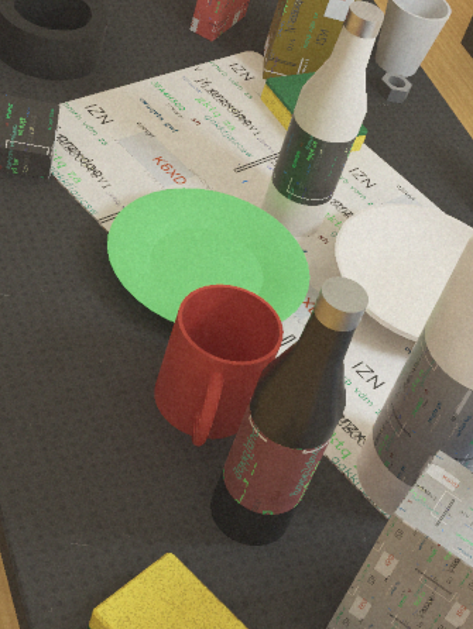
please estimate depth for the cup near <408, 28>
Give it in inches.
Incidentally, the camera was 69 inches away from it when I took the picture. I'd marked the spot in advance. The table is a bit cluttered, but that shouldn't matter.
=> 69
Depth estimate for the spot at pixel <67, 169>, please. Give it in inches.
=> 57.9
